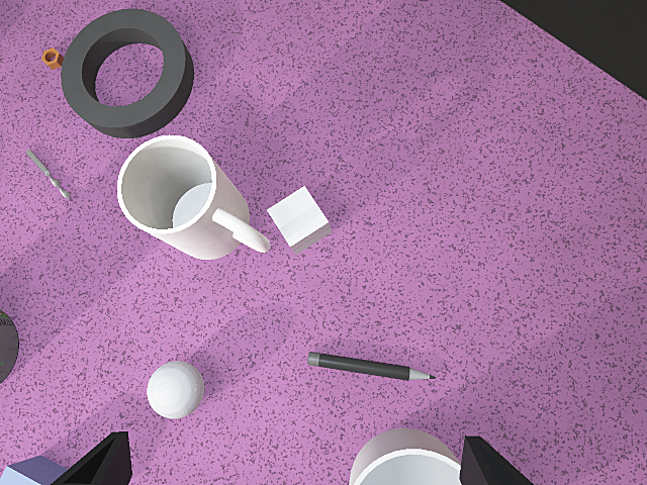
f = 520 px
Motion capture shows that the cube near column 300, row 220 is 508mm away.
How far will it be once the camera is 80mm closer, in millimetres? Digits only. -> 428
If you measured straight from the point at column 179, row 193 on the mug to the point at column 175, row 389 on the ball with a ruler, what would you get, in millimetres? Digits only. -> 205
